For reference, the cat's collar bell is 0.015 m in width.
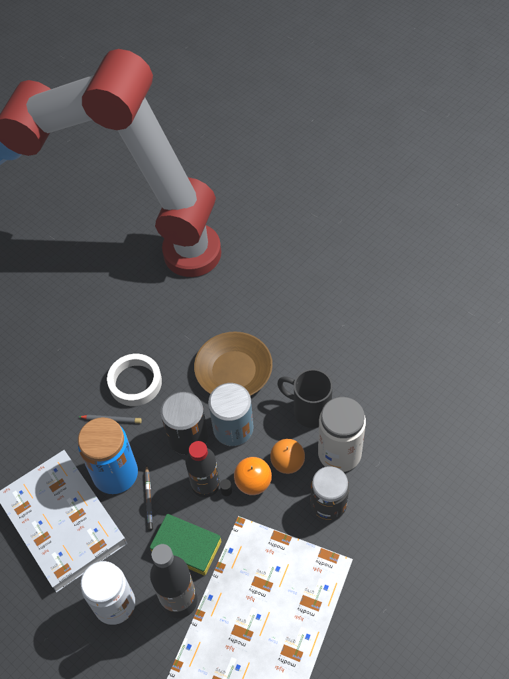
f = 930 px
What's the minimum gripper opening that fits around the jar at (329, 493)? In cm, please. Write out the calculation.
Depth ≈ 154.0 cm
Opposite edges: (311, 493), (348, 493)
Size in the image = 348 - 311 = 37 px
True size = depth · size in the image / focal length = 154.0 · 37 / 930 = 6.1 cm
